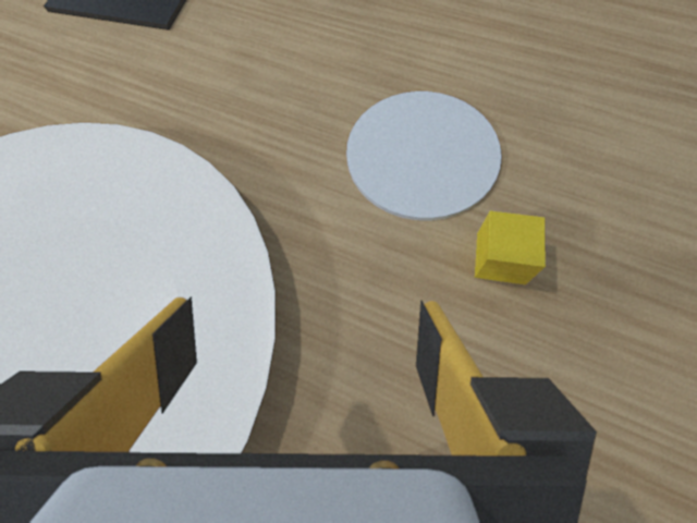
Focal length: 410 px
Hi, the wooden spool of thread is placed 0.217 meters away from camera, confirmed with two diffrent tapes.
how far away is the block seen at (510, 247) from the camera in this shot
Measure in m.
About 0.205 meters
